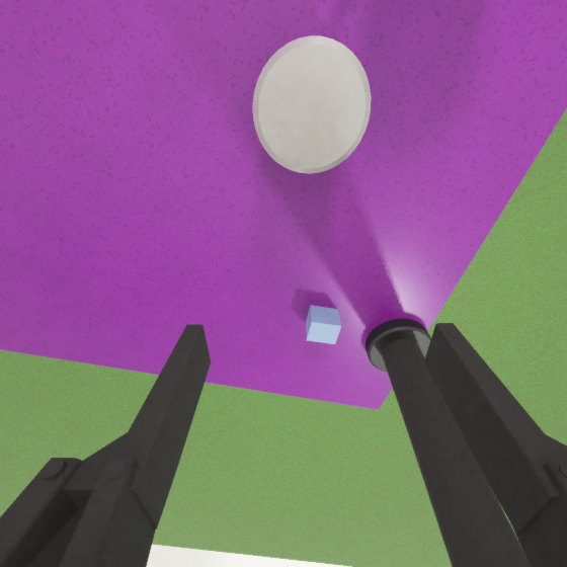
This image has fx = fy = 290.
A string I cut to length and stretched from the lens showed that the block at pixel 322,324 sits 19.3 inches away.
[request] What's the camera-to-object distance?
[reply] Using the given value, 19.3 inches.
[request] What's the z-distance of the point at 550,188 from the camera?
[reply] Depth: 59.6 inches.
